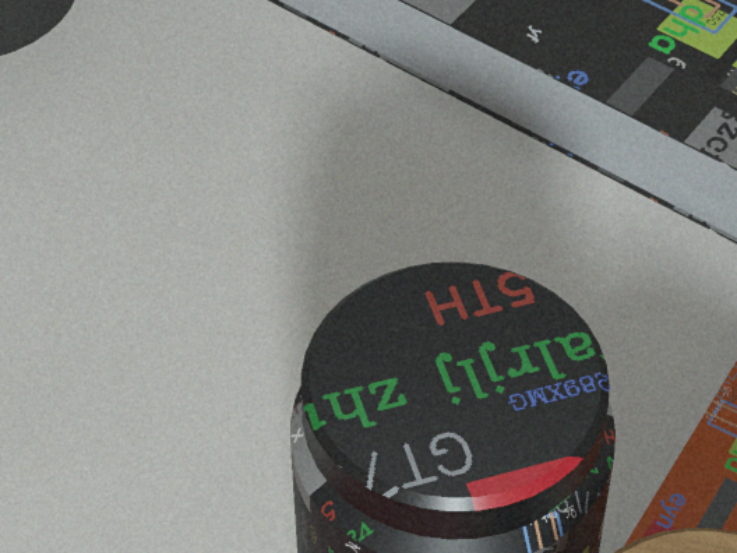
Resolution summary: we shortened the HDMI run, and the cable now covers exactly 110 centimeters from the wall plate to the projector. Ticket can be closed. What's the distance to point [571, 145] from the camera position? Close to 61.7 centimeters.
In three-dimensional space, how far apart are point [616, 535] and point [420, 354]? ~12.4 centimeters
